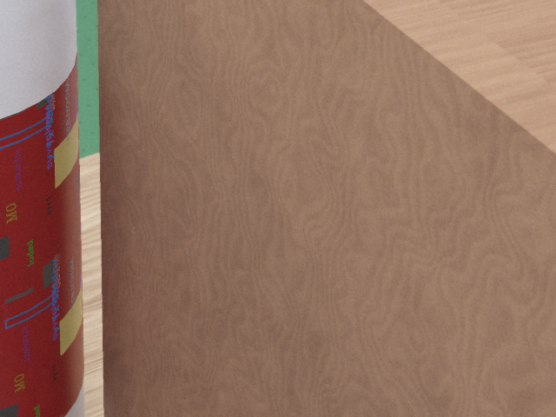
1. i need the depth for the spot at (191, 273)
About 18.7 inches from the camera.
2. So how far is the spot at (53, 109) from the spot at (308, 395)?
I'd say 4.7 inches.
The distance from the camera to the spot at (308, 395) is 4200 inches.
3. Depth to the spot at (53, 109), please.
The camera is 19.4 inches from the spot at (53, 109).
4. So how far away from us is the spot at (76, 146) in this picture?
Close to 20.4 inches.
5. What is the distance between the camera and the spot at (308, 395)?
It looks closer to 16.9 inches, so I'd double-check that 4200 inches.
